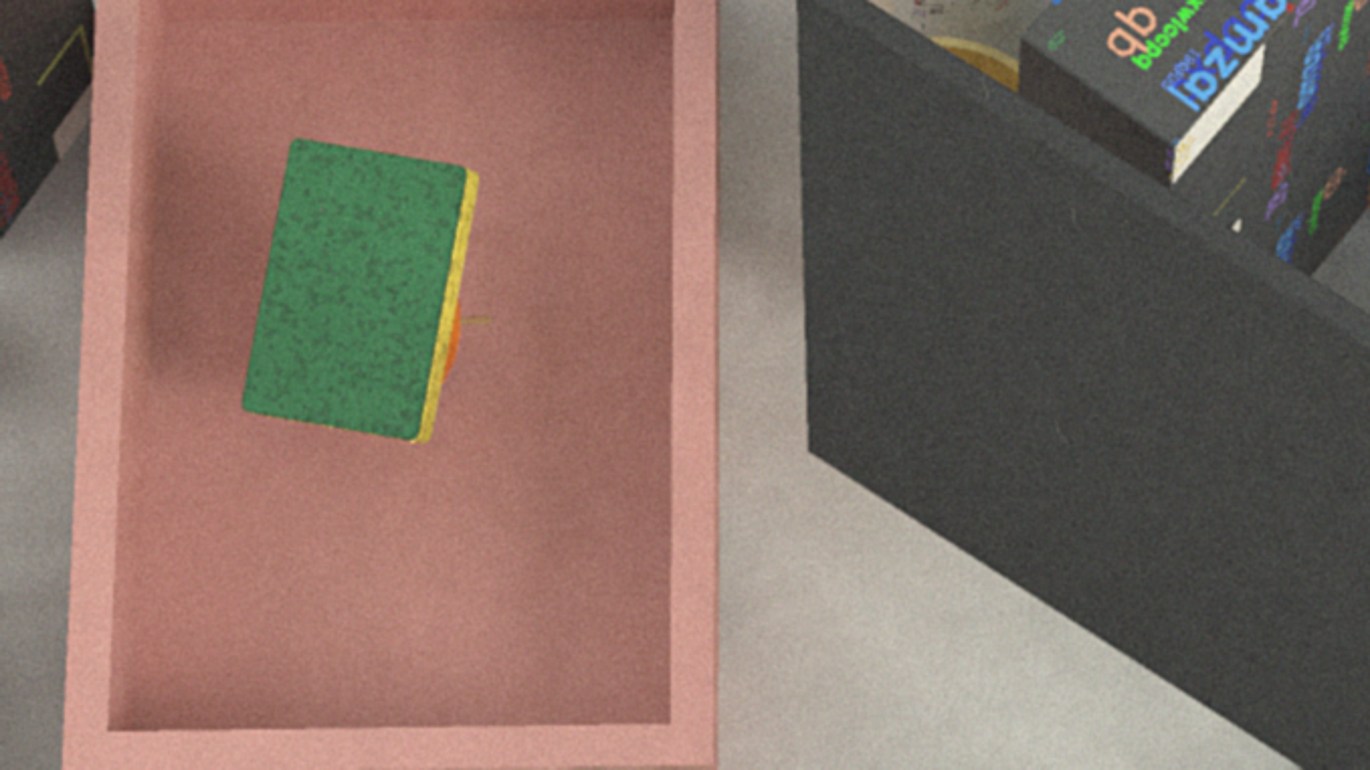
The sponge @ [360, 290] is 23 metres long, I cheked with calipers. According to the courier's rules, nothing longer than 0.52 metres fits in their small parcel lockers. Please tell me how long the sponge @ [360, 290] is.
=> 23 metres can't be right. It looks like about 0.09 metres.
